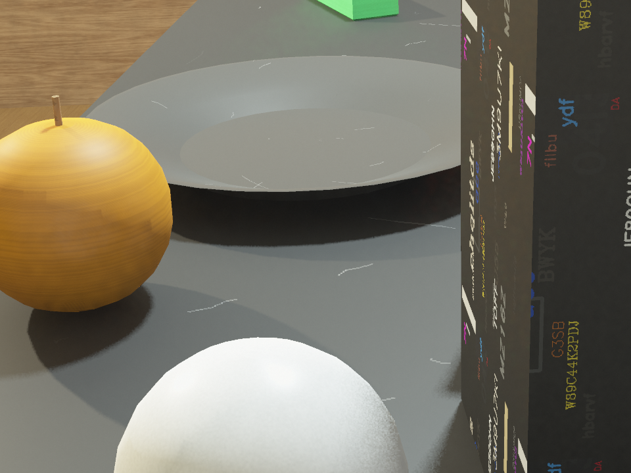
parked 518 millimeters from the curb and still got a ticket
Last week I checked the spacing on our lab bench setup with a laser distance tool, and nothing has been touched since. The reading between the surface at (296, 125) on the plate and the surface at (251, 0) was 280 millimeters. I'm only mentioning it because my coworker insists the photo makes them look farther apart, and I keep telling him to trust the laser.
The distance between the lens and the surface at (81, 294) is 387 millimeters.
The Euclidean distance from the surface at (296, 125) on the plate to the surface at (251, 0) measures 280 millimeters.
